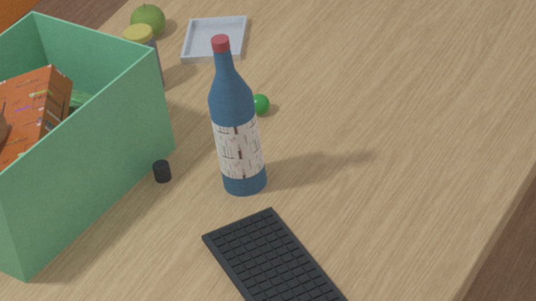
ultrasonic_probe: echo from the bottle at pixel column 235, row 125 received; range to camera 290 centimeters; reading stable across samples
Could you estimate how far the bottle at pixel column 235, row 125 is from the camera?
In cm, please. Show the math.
Distance from the camera ≈ 290.0 cm (your figure)
So the depth is 290.0 cm.
